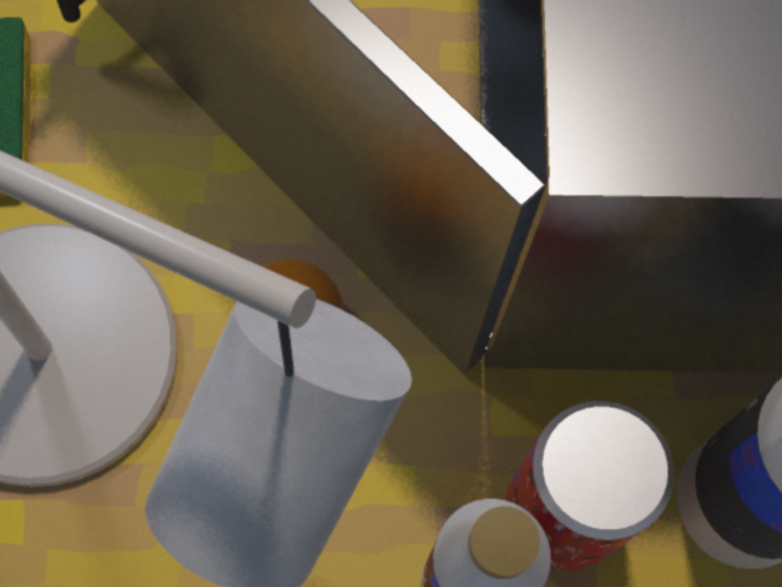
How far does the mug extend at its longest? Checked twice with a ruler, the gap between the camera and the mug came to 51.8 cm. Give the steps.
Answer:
Depth = 51.8 cm (as stated)
Edge pixels: (205, 579), (340, 309)
Apparent size = √((340 − 205)² + (579 − 309)²) = 302 px
Focal length ≈ 1330 px
Actual size = depth × apparent size / focal length = 51.8 × 302 / 1330 = 11.8 cm
